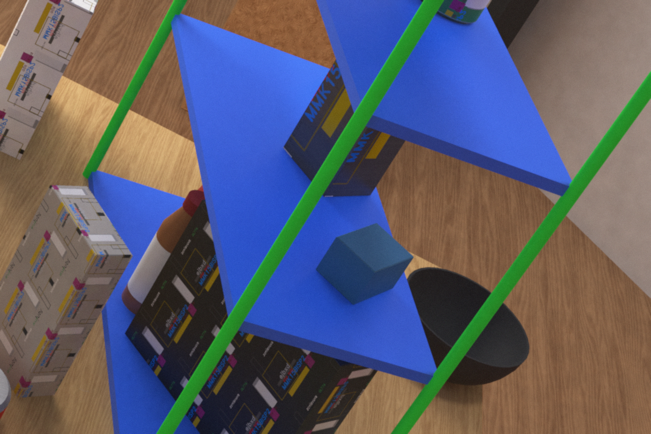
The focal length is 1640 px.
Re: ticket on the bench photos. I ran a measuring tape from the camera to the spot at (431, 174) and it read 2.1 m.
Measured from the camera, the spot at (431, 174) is 2.1 m away.
